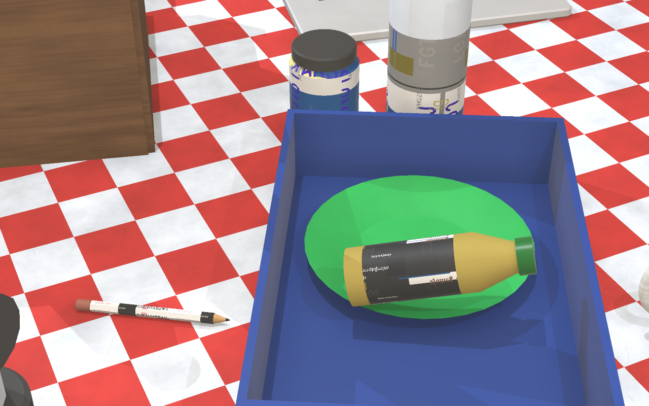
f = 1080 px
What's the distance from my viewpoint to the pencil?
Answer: 0.898 meters
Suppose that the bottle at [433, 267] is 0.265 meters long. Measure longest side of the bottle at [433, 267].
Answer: 0.265 meters
